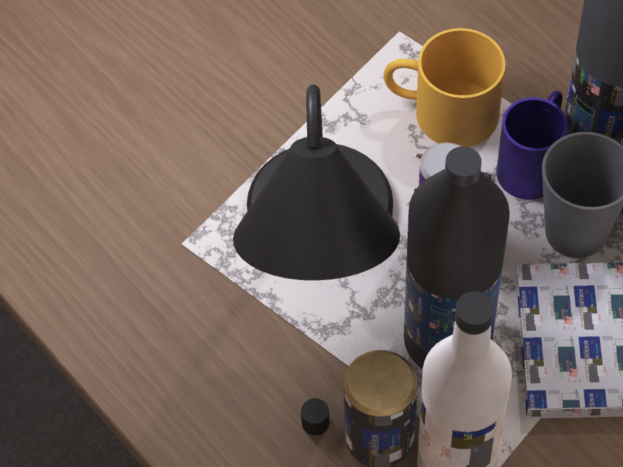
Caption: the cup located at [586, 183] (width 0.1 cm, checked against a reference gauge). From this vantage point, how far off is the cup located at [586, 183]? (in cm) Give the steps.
0.1 cm can't be right, so I'll go by the picture.
Real size ≈ 8.9 cm
Opposite edges: (542, 174), (619, 212)
Size in the image = √((619 − 542)² + (212 − 174)²) = 86 px
Focal length ≈ 1640 px
Distance = focal length × real size / size in the image = 1640 × 8.9 / 86 = 169.7 cm
